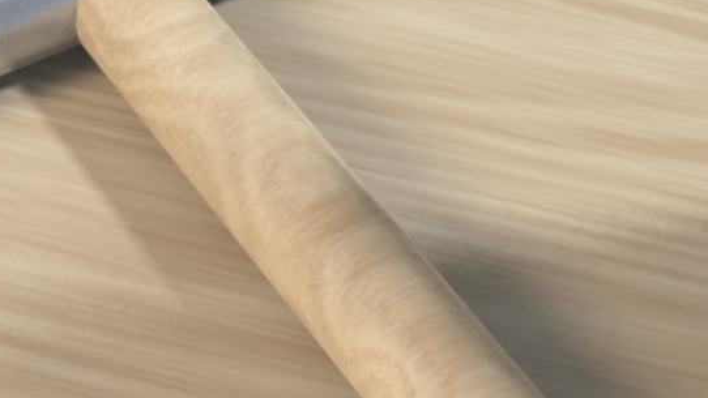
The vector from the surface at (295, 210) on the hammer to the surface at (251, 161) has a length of 1.5 centimetres.
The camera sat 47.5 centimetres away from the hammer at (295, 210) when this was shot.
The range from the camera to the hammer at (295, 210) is 47.5 centimetres.
